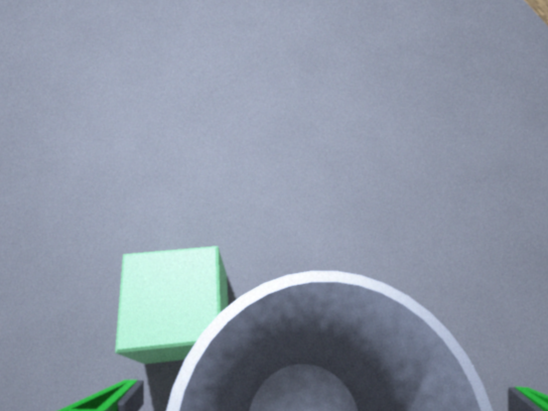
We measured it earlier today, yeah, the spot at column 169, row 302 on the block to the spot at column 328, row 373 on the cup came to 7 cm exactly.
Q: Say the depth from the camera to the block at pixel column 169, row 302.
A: 14.2 cm
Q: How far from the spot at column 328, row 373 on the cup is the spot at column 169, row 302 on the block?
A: 7 cm
